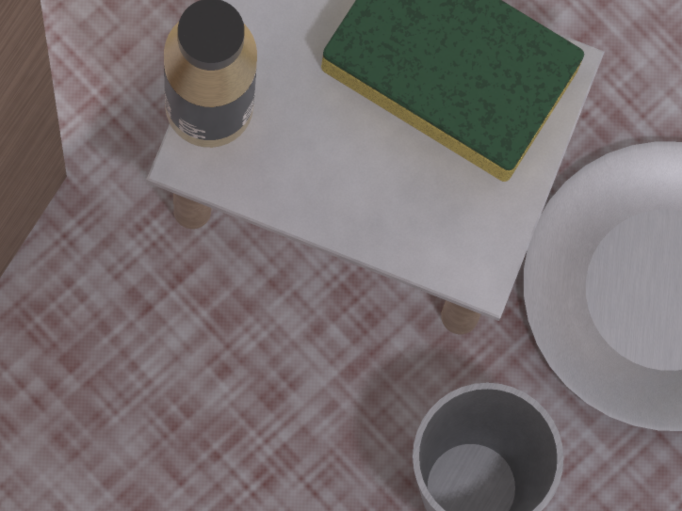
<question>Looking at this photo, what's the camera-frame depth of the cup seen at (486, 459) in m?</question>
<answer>1.77 meters</answer>
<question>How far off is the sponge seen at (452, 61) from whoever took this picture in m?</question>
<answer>1.68 meters</answer>
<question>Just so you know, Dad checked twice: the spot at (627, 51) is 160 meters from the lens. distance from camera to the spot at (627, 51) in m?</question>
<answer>160 meters can't be right. It looks like about 1.82 meters.</answer>
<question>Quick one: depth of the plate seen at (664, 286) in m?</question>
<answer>1.8 meters</answer>
